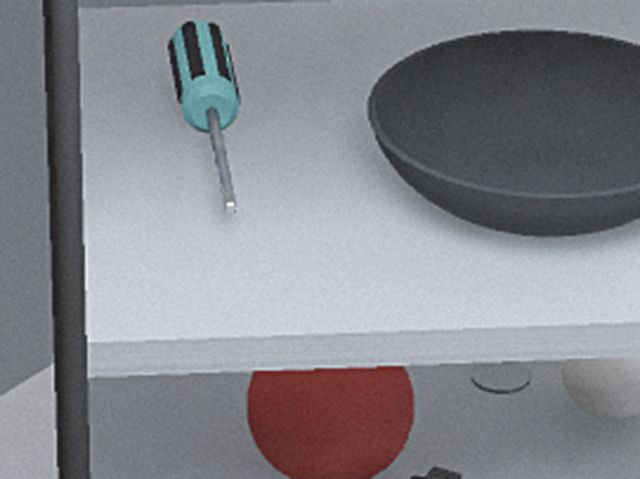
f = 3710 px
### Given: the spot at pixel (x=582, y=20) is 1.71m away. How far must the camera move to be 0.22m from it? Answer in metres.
1.49

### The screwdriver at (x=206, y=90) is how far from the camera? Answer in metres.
1.6

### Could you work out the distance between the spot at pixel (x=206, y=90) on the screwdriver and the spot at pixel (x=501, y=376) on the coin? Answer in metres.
0.25

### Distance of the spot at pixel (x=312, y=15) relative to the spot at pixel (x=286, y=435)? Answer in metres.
0.2

